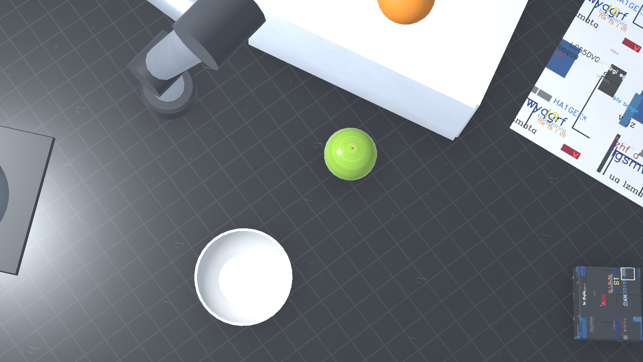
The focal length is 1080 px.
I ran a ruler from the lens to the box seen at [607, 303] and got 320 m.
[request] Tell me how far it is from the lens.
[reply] That 320 m doesn't fit this picture. I'd estimate 1.319 m.
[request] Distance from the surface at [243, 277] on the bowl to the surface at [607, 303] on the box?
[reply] Somewhere around 0.446 m.
